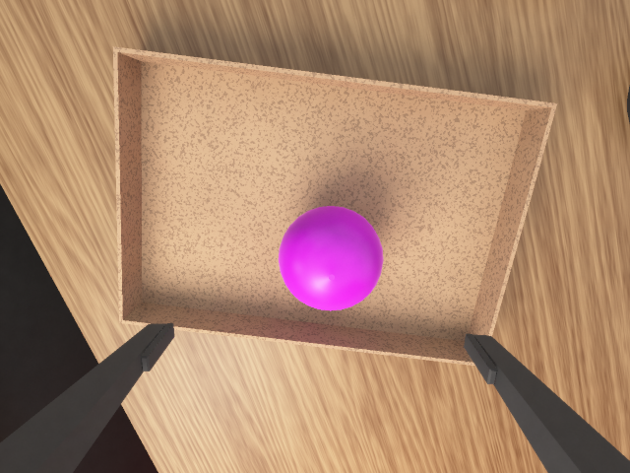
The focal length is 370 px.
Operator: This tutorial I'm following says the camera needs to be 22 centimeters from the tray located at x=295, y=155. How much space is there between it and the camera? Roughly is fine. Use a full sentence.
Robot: Along the camera's viewing axis, the tray located at x=295, y=155 is 26 centimeters out.
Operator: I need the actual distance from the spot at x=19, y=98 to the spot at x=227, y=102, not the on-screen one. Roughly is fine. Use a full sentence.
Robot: Measured in 3D, the distance from the spot at x=19, y=98 to the spot at x=227, y=102 is 14 centimeters.
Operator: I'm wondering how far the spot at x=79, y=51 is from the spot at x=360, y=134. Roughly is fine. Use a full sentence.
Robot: The spot at x=360, y=134 and the spot at x=79, y=51 are 19 centimeters apart.
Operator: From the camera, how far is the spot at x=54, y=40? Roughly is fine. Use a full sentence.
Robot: Relative to the camera, the spot at x=54, y=40 sits at a depth of 24 centimeters.
